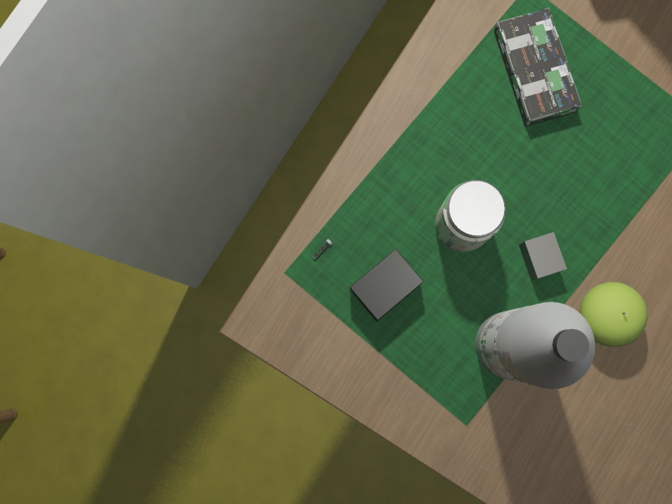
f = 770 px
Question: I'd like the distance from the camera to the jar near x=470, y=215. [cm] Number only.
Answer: 89.5

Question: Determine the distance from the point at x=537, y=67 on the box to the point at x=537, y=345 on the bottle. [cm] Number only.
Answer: 44.3

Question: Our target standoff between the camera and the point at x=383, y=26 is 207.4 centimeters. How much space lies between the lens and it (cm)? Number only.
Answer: 189.7

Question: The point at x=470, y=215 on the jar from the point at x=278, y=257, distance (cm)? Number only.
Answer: 27.5

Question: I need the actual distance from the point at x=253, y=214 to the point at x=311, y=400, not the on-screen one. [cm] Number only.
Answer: 46.1

